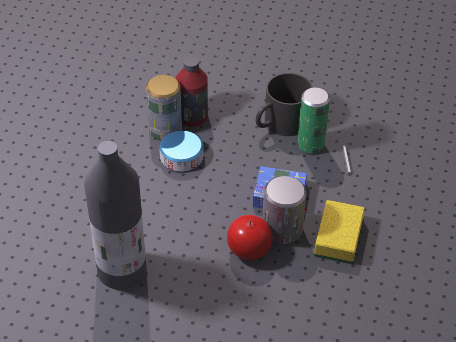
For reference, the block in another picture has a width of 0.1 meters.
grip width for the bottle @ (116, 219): 0.09 meters.
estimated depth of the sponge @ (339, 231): 1.75 meters.
